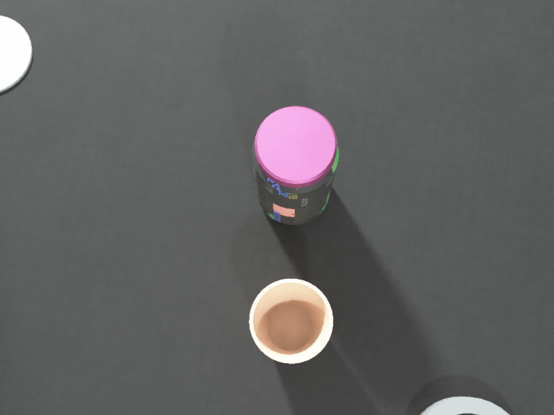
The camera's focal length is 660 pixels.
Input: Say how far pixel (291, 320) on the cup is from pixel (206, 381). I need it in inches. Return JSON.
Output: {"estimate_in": 3.7}
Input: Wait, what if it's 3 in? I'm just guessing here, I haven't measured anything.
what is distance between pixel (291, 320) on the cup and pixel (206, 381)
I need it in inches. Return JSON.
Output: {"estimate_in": 3.7}
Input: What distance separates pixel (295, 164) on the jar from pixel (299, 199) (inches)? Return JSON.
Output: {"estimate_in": 1.7}
